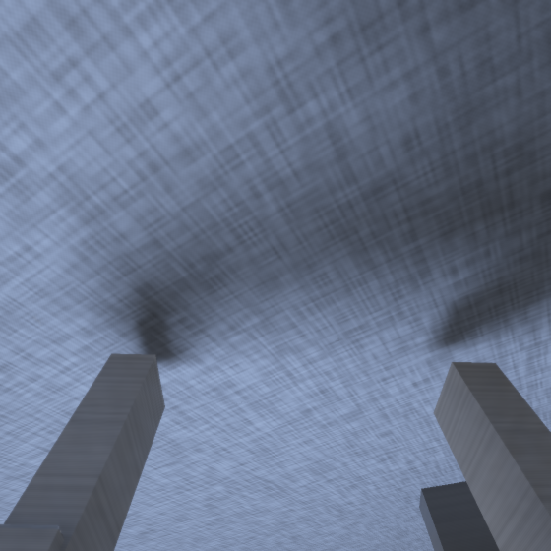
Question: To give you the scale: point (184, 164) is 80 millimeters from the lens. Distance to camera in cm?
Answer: 8 cm.

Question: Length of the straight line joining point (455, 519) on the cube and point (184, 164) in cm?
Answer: 25.9 cm.

